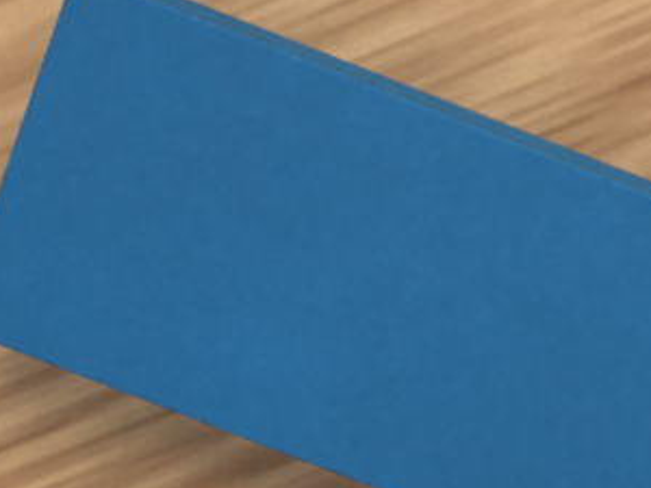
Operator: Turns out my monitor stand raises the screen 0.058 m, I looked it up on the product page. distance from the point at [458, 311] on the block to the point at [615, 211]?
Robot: 0.029 m.
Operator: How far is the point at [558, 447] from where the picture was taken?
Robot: 0.172 m.
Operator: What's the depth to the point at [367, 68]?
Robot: 0.193 m.
